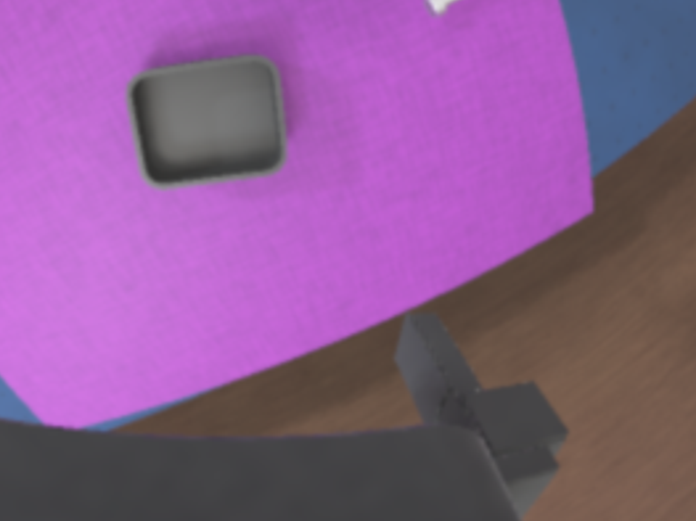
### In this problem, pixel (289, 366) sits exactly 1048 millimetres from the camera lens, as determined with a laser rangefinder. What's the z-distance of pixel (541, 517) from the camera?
559 millimetres.

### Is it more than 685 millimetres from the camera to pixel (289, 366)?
Yes.

